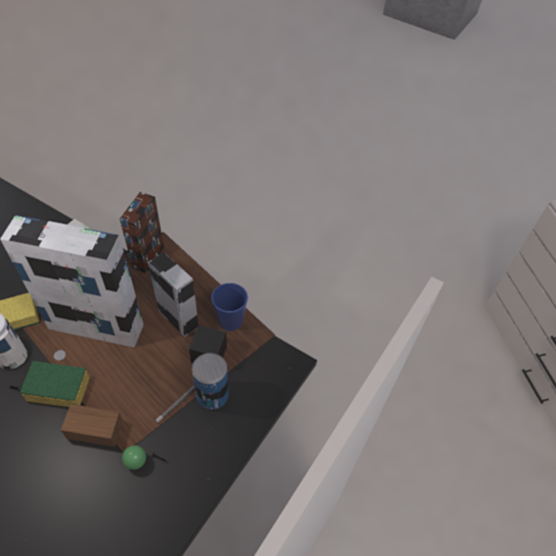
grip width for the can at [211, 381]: 6.1 cm
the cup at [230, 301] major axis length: 10.2 cm
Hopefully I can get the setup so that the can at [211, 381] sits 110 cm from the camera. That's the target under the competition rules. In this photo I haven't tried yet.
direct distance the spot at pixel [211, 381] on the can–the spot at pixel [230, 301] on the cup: 25.8 cm
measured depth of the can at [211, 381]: 105.4 cm
